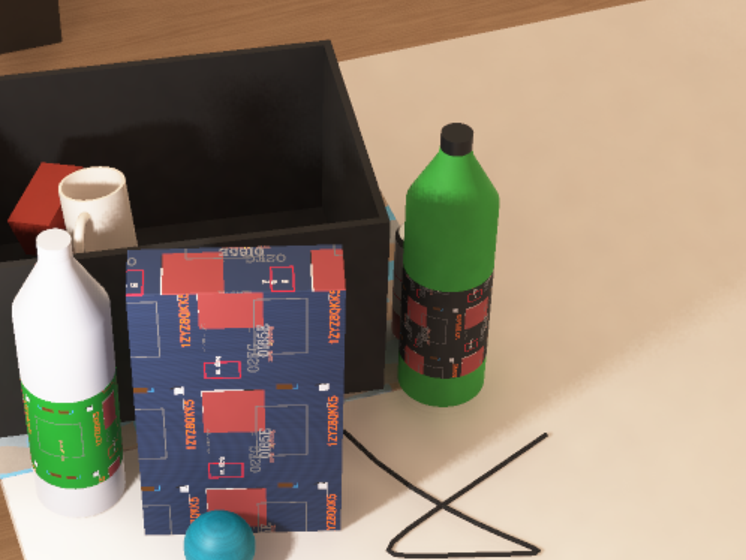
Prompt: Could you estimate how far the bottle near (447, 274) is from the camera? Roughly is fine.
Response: about 1.9 m

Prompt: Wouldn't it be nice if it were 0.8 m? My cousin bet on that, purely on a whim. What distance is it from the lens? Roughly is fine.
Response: about 1.9 m

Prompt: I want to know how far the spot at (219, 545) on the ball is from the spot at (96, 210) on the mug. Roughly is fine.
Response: about 0.4 m

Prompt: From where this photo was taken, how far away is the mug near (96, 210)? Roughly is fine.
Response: about 2 m

